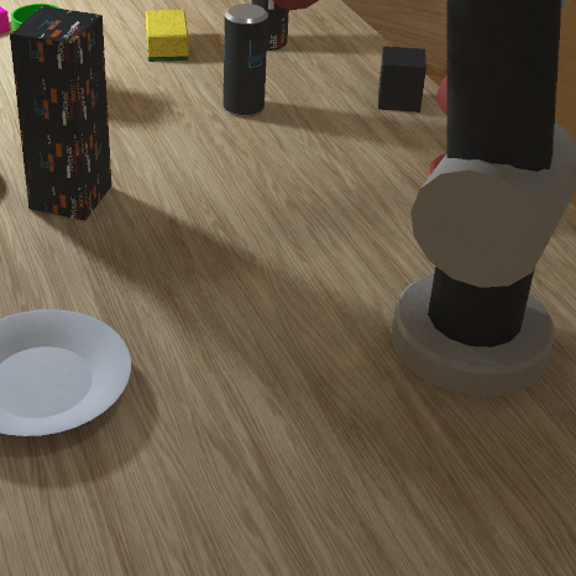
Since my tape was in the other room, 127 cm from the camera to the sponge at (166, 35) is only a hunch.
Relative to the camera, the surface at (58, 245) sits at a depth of 110 cm.
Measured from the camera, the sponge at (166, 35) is 142 cm away.
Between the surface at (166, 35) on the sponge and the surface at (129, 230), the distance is 41 cm.
